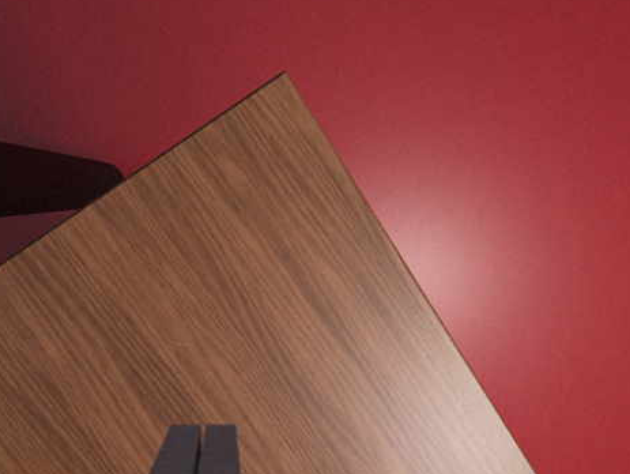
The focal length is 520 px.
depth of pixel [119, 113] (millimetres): 1034
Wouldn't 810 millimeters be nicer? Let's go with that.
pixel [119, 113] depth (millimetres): 1034
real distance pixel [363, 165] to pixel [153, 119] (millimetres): 442
